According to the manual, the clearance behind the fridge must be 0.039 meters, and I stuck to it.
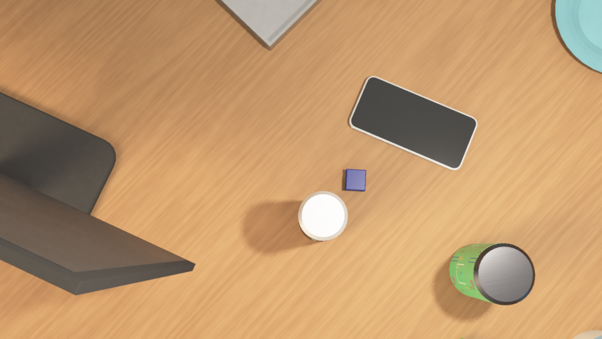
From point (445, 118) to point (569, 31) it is 0.199 meters.
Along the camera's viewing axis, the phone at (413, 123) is 0.817 meters out.
